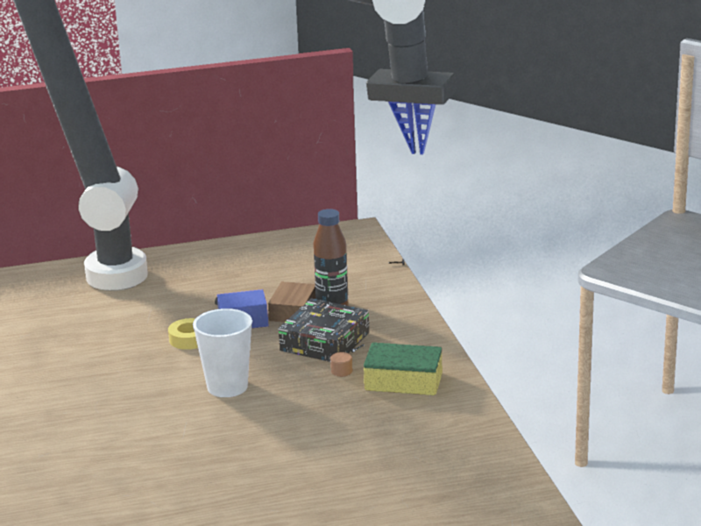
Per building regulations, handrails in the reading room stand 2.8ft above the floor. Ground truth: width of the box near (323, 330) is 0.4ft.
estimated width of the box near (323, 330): 0.4ft
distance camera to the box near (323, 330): 7.8ft
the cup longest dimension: 0.4ft
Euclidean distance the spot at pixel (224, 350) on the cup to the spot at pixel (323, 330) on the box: 0.6ft
